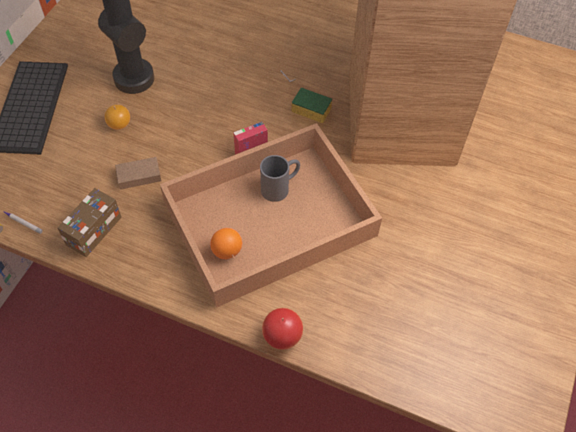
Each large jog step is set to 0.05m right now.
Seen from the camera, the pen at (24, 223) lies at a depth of 1.57m.
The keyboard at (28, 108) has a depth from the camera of 1.75m.
